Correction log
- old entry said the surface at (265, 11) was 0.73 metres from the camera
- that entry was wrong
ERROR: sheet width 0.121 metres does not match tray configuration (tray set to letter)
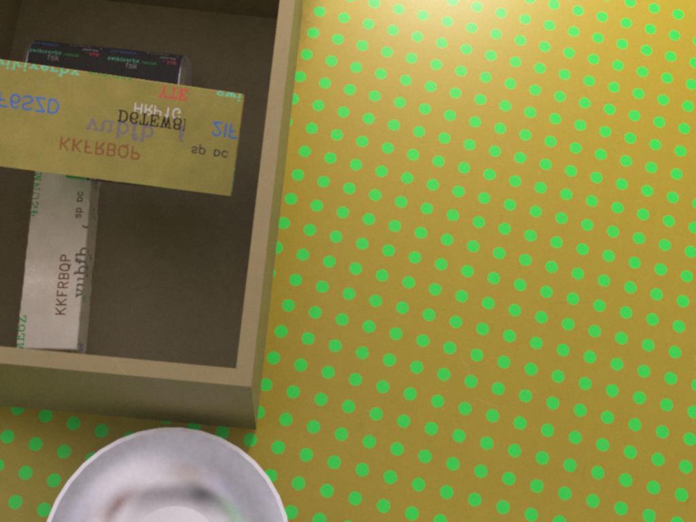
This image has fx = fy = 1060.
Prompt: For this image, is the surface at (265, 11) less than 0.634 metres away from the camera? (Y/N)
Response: N

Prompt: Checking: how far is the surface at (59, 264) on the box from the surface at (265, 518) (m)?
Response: 0.254 metres

